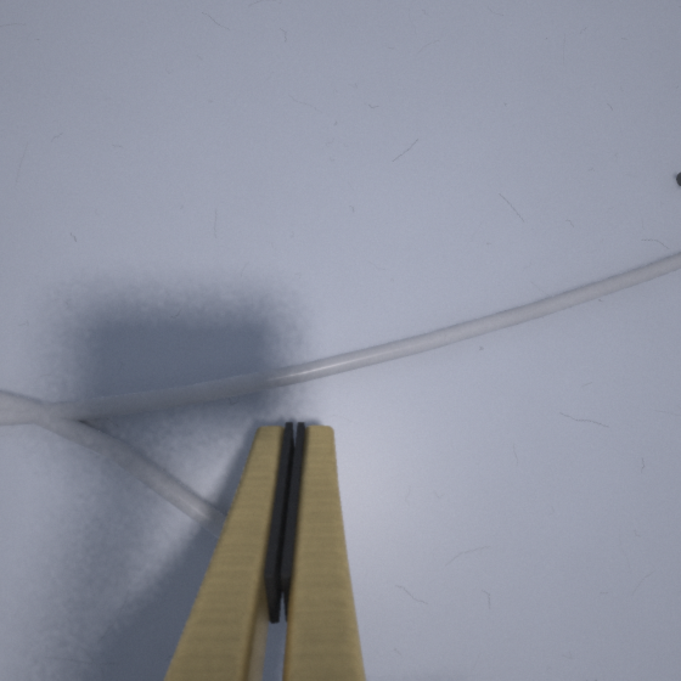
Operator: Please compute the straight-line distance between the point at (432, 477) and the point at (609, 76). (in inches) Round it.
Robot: 5 in.
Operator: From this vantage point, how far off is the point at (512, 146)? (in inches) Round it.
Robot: 6 in.
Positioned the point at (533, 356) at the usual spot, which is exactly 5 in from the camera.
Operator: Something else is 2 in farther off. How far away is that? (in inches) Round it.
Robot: 7 in.
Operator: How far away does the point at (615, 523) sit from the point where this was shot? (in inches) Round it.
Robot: 5 in.
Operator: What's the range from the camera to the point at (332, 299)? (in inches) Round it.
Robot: 5 in.
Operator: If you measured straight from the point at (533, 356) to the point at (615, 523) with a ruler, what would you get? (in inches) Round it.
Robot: 2 in.
